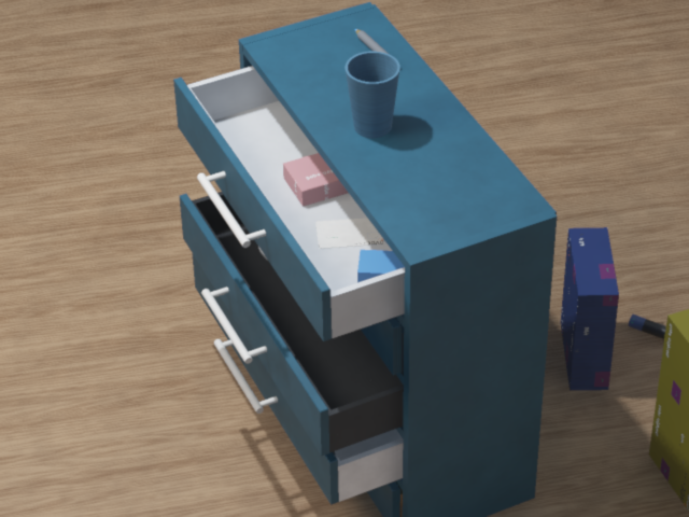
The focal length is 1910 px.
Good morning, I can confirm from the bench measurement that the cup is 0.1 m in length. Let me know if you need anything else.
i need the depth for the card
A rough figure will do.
That's 2.3 m.

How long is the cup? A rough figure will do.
0.1 m.

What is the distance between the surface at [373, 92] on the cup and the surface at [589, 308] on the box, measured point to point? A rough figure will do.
Straight line: 0.5 m.

